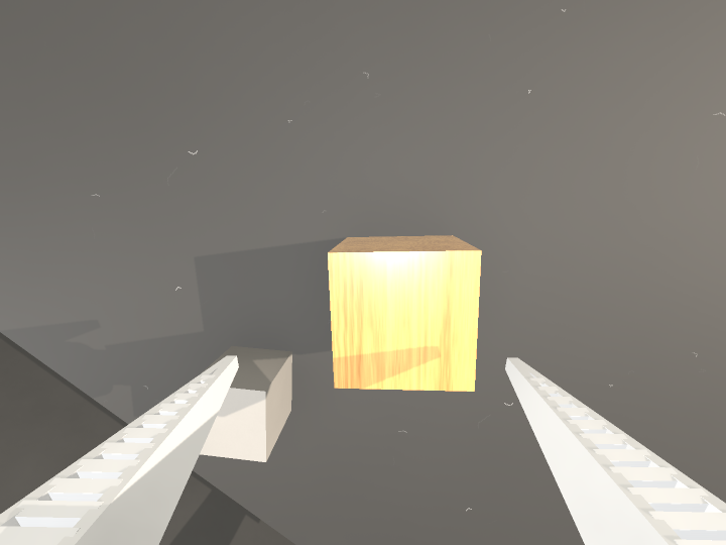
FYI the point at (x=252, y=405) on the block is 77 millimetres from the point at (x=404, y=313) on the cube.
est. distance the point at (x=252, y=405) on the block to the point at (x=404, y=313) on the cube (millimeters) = 77
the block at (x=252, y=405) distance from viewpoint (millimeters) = 135
